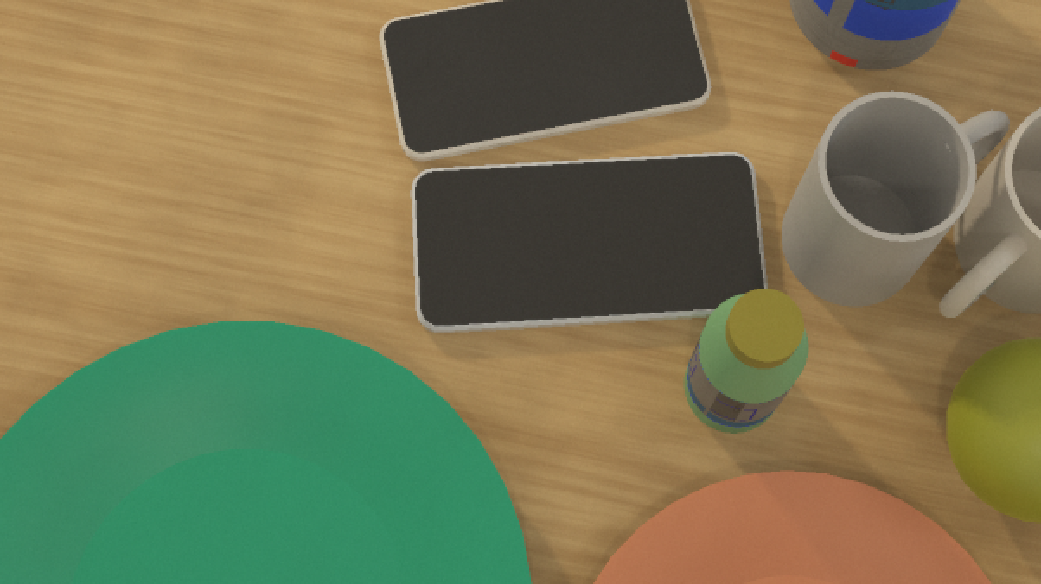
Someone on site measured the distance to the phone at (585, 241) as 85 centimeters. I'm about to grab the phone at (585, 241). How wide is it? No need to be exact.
8 centimeters
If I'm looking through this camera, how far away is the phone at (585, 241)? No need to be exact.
85 centimeters
